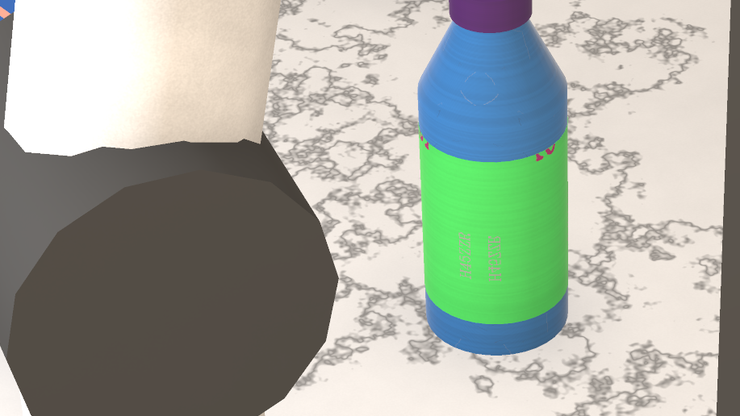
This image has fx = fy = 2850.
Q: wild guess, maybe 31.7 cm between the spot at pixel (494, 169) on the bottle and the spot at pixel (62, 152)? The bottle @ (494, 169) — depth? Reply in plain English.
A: Close to 103.4 cm.
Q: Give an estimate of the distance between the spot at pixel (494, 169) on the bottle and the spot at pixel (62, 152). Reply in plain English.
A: Somewhere around 27 cm.
